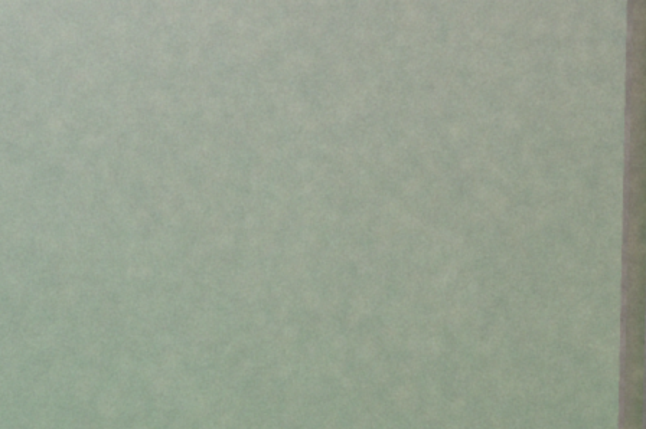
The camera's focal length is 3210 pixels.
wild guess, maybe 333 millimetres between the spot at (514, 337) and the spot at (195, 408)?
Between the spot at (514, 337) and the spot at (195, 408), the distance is 67 millimetres.
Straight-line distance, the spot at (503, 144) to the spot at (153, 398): 93 millimetres.
